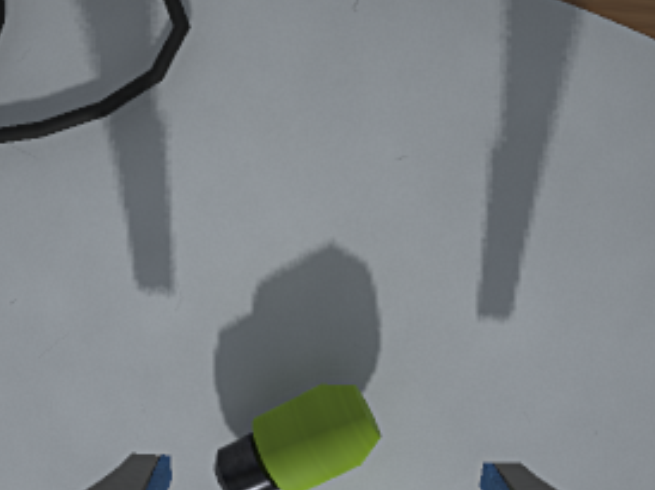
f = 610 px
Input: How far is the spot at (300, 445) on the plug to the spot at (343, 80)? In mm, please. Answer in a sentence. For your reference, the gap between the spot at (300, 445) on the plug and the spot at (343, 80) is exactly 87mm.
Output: I'll go with the given 87mm.
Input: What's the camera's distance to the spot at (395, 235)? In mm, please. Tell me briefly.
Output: 151mm.
